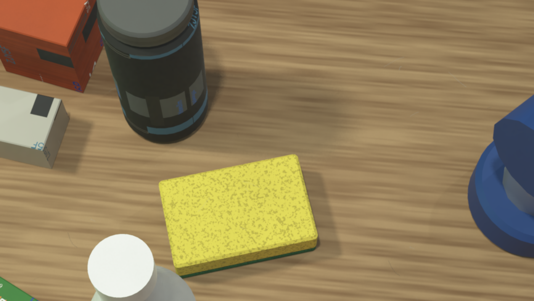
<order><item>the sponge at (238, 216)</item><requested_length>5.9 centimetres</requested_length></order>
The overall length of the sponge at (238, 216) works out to 9.8 centimetres.
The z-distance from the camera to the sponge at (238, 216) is 67.9 centimetres.
